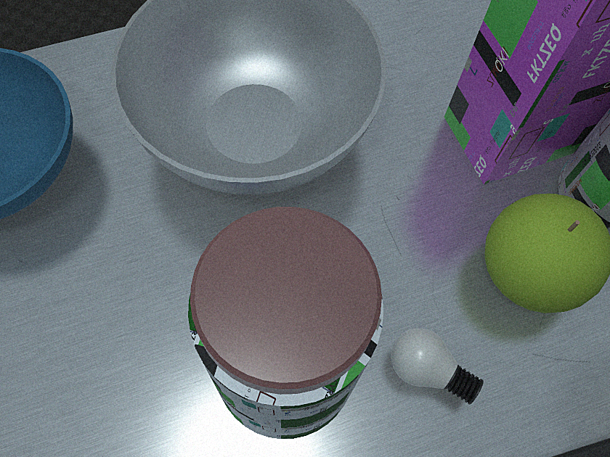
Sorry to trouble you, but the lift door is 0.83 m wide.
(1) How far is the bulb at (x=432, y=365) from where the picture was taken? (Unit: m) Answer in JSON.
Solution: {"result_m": 0.346}
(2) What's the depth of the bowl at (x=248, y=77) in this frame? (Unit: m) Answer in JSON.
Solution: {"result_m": 0.458}
